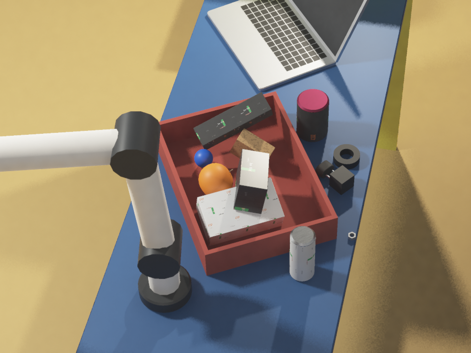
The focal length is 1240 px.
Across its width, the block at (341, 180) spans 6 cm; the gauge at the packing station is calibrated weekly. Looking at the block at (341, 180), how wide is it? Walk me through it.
Physical size = 6.0 cm, as given
So the width is 6.0 cm.
